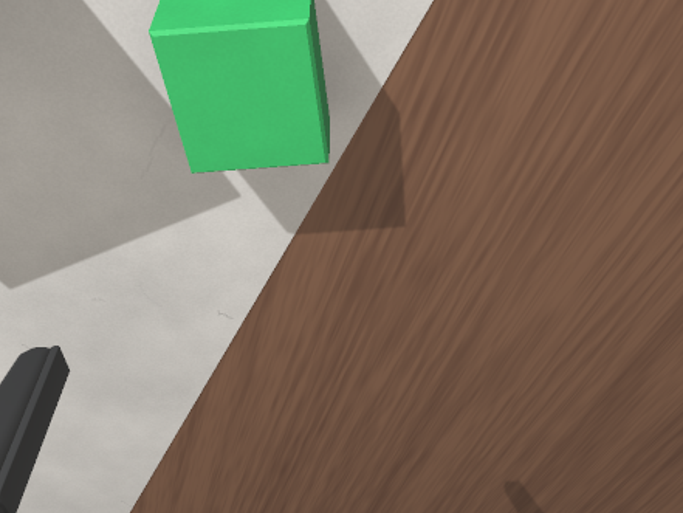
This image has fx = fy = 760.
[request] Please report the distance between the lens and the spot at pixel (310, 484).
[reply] 335 mm
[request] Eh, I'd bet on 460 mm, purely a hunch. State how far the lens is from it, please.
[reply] 335 mm
